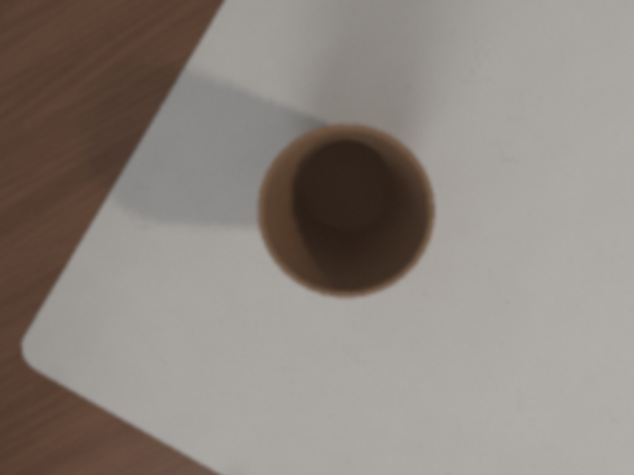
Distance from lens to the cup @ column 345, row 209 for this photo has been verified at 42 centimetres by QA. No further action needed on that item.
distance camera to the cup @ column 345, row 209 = 42 centimetres.
